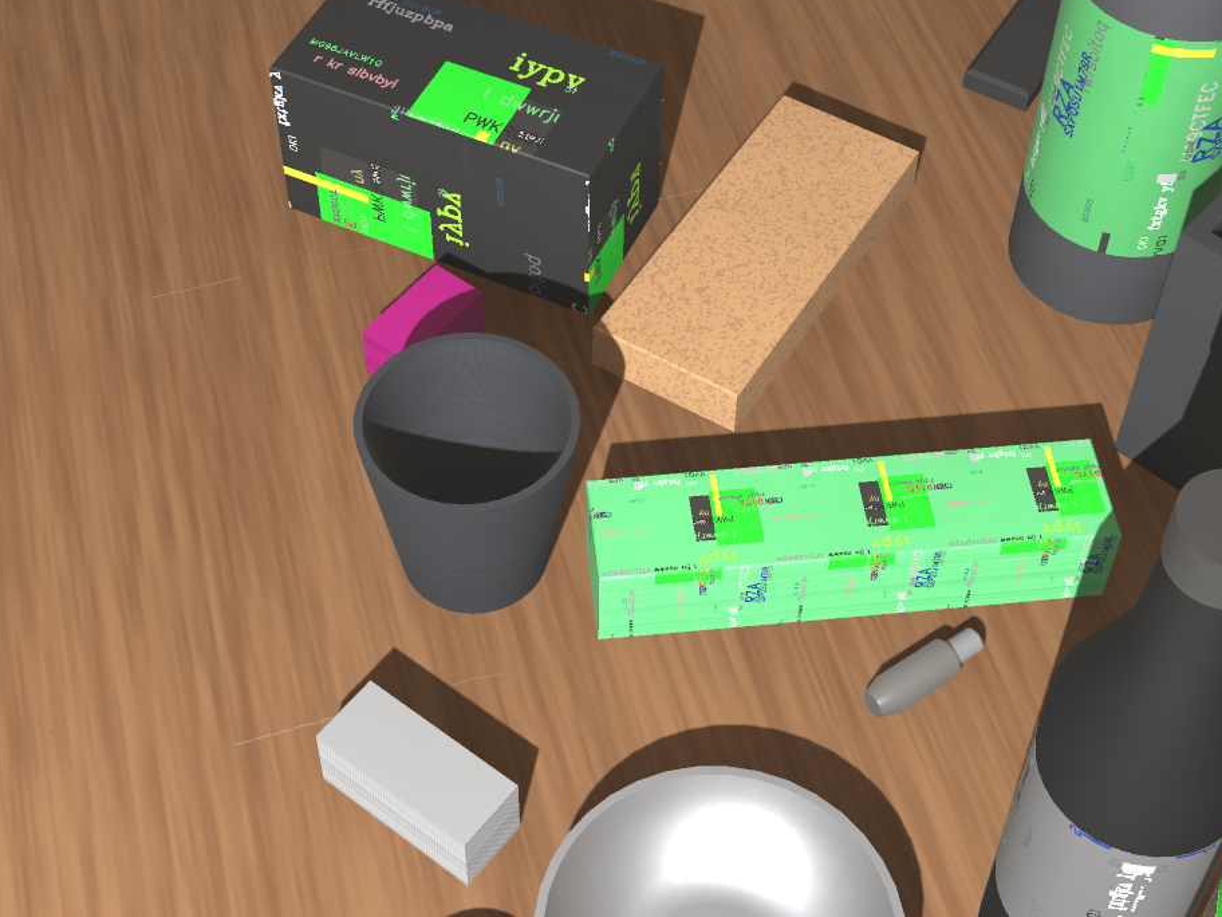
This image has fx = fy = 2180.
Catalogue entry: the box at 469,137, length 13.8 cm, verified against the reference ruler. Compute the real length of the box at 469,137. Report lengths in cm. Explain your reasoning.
Physical size = 13.8 cm (as stated)
So the length is 13.8 cm.
